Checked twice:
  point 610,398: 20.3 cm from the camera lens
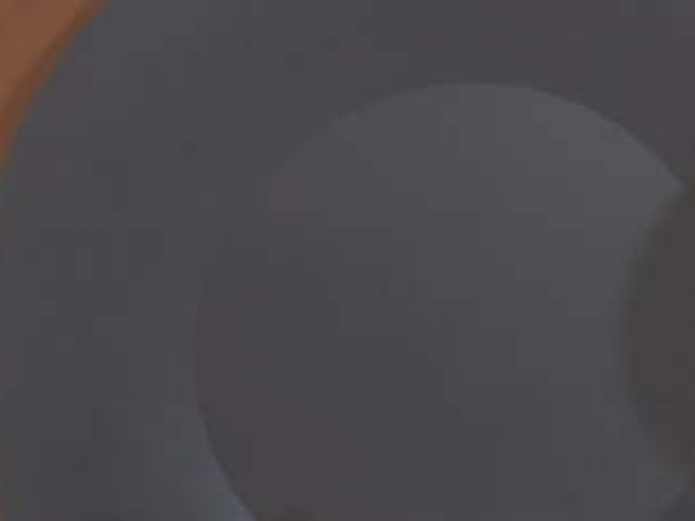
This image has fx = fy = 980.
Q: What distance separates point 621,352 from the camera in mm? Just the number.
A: 202
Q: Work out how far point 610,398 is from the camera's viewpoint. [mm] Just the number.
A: 203
